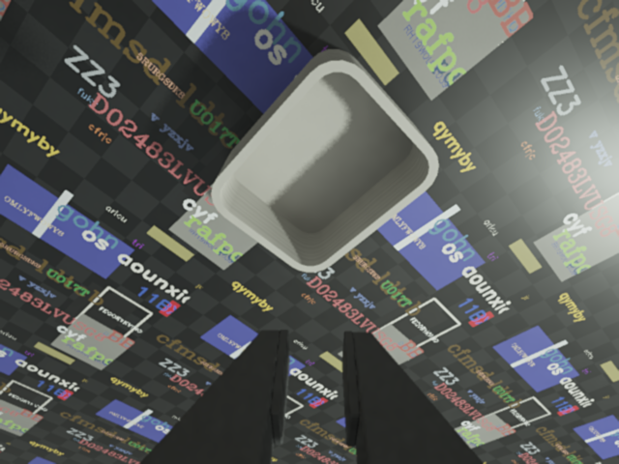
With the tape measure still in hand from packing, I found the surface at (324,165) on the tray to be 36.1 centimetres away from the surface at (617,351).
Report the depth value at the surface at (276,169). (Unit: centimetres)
About 25.3 centimetres.

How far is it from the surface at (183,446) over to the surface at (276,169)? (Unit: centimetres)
About 19.3 centimetres.

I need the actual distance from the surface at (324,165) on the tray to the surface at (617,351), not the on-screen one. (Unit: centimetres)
36.1 centimetres.

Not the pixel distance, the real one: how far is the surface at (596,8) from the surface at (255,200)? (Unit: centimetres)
About 23.2 centimetres.

